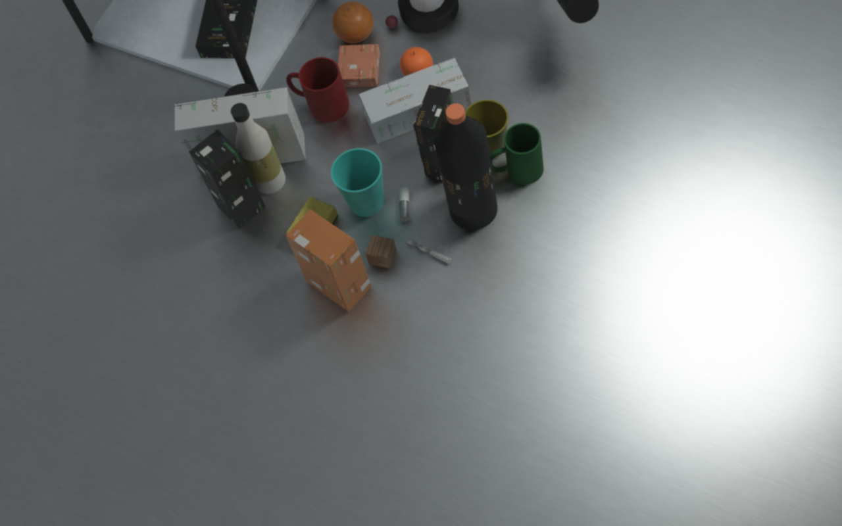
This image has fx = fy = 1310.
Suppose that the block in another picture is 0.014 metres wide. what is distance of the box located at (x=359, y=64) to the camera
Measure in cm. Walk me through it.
Physical span ~ 7.7 cm
Opposite edges: (339, 66), (378, 65)
Apparent span = sqrt((378 - 339)**2 + (66 - 65)**2) = 39 px
Distance from the camera = focal length * physical span / apparent span = 1310 * 7.7 / 39 = 258.6 cm
